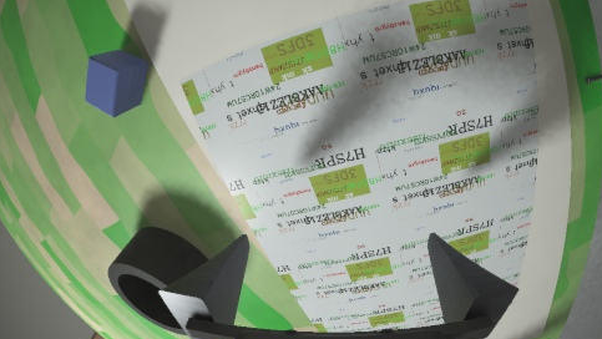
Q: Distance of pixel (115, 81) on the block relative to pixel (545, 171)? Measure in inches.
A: 11.1 inches
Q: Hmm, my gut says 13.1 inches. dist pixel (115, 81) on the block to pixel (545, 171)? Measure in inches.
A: 11.1 inches
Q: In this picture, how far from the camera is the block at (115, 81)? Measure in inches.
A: 5.1 inches
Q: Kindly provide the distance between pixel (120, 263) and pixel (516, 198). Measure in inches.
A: 12 inches
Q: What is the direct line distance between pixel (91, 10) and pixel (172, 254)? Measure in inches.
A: 7.8 inches
